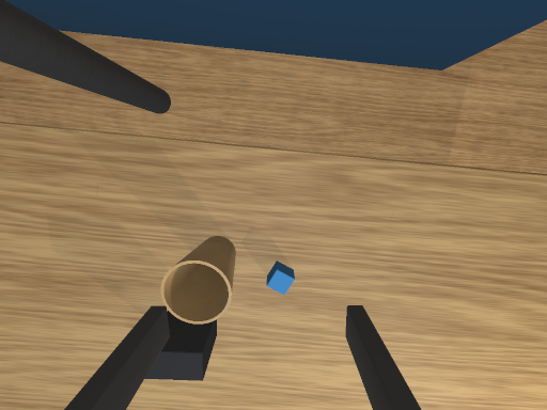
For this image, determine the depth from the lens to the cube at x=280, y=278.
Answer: 30.8 centimetres
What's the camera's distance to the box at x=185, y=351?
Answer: 27.7 centimetres
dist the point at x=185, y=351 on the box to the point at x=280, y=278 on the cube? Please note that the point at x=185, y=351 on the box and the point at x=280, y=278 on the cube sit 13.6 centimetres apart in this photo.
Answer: 13.6 centimetres
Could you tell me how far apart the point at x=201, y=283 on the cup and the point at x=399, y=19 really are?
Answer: 75.4 centimetres
